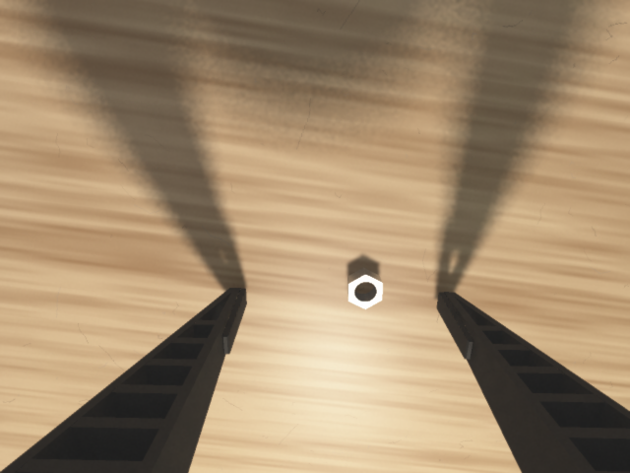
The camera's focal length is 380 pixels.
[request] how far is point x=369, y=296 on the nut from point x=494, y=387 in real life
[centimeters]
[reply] 5.6 centimeters
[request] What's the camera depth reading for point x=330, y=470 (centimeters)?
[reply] 18.8 centimeters
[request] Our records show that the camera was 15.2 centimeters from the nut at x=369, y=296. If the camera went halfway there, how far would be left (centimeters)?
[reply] 7.6 centimeters
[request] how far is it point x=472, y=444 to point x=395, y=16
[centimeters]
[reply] 18.7 centimeters
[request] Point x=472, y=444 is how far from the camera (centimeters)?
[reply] 18.3 centimeters
